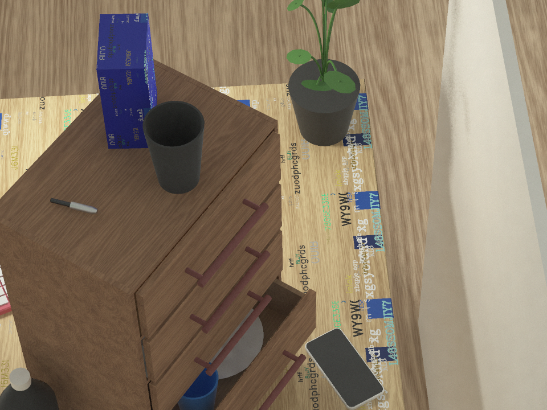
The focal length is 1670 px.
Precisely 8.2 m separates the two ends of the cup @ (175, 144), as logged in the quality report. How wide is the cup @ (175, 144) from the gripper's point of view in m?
0.07 m
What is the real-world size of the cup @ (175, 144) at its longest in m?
8.2 m can't be right. It looks like about 0.13 m.
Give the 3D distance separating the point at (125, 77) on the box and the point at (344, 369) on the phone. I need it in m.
0.78 m
